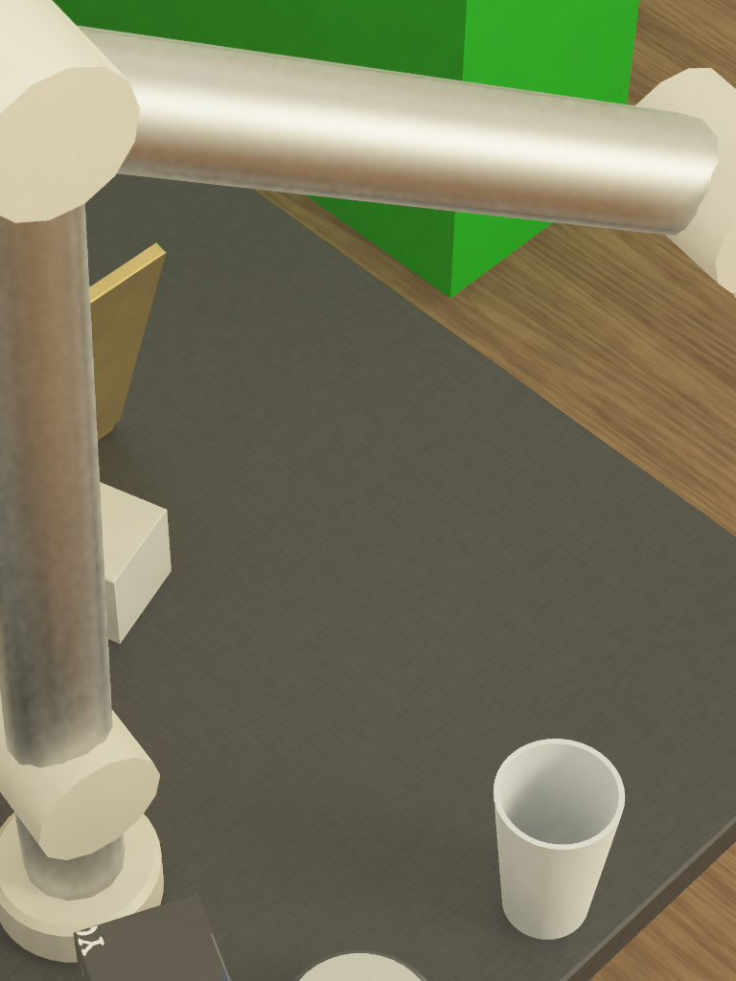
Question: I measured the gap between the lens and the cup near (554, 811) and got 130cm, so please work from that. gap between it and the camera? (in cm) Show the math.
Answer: Distance from the camera = 130.0 cm (given)
So the depth is 130.0 cm.
